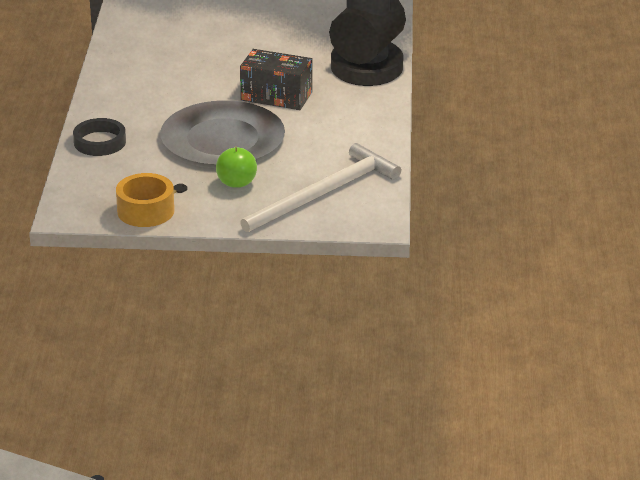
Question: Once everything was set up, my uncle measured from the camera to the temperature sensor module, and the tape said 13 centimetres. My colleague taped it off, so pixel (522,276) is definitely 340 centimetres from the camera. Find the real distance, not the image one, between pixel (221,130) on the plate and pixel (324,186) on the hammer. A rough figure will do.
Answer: 22 centimetres

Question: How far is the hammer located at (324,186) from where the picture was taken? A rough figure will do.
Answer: 243 centimetres

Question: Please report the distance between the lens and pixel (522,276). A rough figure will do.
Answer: 340 centimetres

